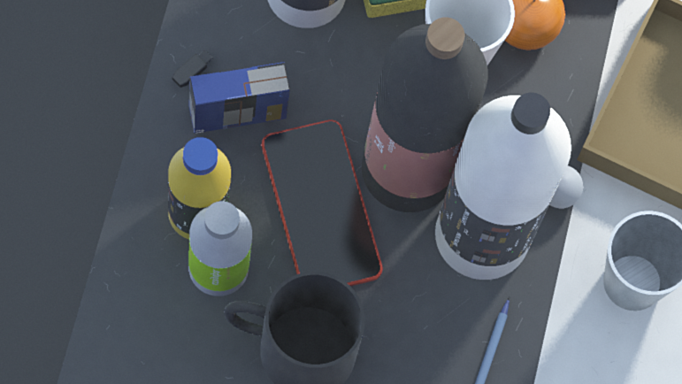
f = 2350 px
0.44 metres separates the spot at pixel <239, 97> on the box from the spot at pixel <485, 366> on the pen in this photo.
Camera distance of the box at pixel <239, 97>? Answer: about 2.84 metres
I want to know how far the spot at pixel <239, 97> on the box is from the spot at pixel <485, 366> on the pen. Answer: 0.44 metres
